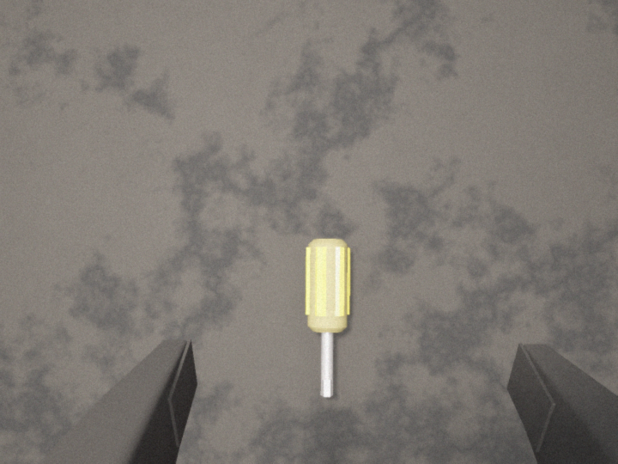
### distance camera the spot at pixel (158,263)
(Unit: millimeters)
about 312 millimetres

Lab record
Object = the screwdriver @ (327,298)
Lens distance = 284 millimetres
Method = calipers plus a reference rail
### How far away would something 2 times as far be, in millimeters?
568 millimetres

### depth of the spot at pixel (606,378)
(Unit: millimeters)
about 303 millimetres

